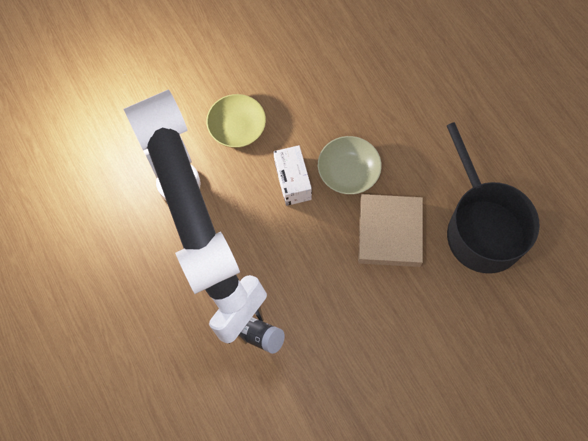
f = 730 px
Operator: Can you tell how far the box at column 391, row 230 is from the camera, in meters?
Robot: 1.8 m
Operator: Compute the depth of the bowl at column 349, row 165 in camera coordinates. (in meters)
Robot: 1.9 m
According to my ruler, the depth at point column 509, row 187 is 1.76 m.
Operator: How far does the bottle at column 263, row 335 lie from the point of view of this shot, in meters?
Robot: 1.44 m
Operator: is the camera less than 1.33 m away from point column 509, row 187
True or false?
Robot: false
